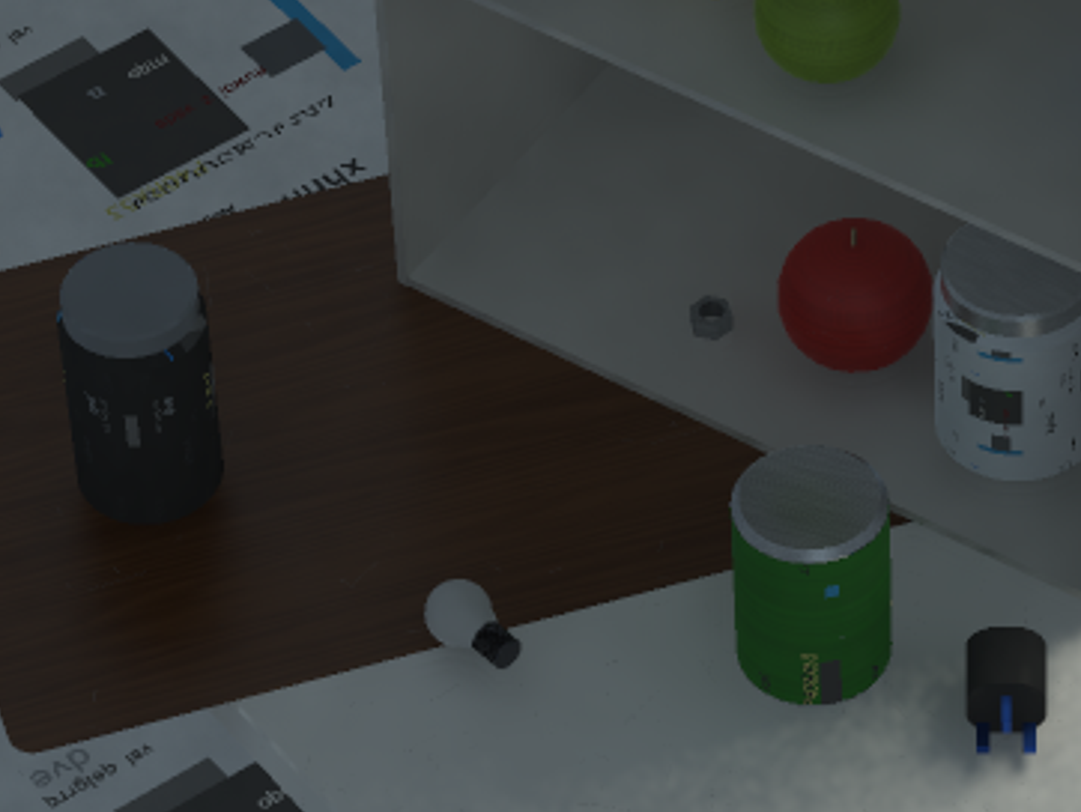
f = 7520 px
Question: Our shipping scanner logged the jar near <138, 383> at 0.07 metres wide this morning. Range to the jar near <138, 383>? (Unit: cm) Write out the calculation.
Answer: Real span = 7.0 cm (from the question)
Endpoints: (66, 393), (214, 373)
Span in pixels = √((214 - 66)² + (393 - 373)²) = 149 px
Distance = focal length × real span / span in pixels = 7520 × 7.0 / 149 = 353.3 cm
